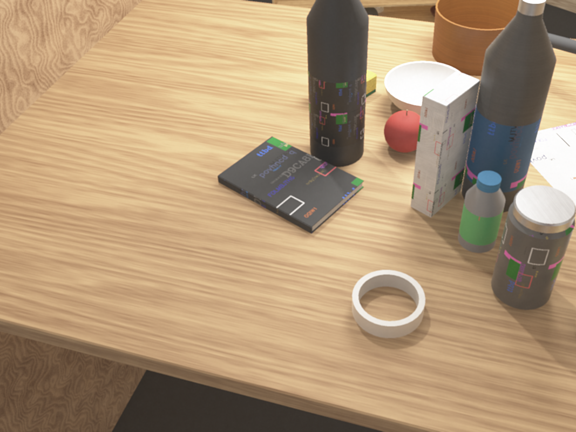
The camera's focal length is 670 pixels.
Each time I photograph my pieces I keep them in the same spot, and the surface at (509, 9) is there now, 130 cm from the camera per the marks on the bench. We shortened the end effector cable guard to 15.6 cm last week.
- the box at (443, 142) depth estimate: 89 cm
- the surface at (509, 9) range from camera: 130 cm
